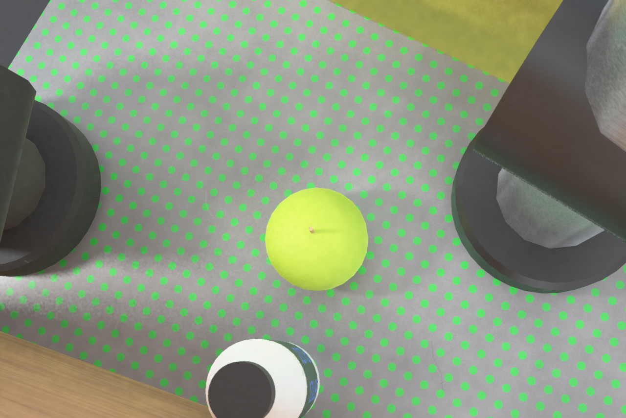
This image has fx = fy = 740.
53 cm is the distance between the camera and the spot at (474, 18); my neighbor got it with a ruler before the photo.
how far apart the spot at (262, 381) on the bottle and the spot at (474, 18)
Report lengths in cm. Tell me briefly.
33.3 cm
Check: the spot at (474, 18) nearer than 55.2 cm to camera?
yes
